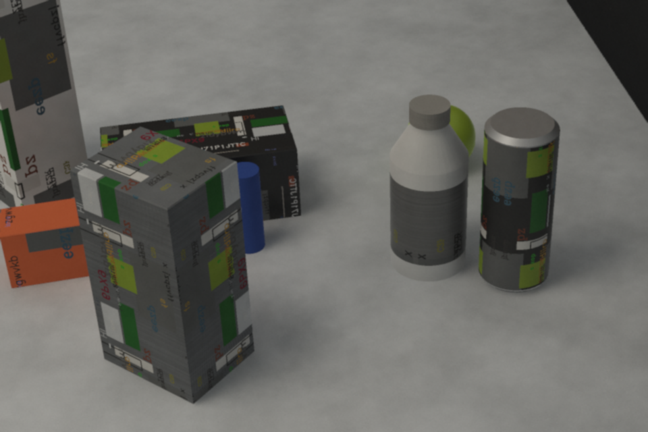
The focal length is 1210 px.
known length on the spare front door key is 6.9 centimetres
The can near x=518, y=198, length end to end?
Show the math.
Distance from the camera ~ 88.7 cm
Opposite edges: (514, 292), (523, 107)
Size in the image = sqrt((523 - 514)**2 + (292 - 107)**2) = 185 px
True size = distance from the camera * size in the image / focal length = 88.7 * 185 / 1210 = 13.6 cm
